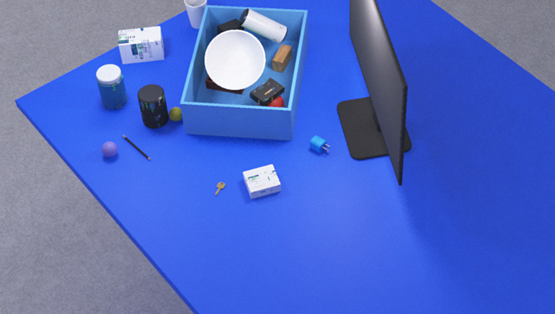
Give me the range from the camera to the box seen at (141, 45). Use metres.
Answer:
Roughly 3.14 m.
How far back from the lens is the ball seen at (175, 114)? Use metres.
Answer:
Around 3 m.
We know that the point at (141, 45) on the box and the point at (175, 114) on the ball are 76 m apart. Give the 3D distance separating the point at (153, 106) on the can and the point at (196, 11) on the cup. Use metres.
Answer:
~0.41 m
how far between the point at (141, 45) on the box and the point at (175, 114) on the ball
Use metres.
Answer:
76 m can't be right. It looks like about 0.27 m.
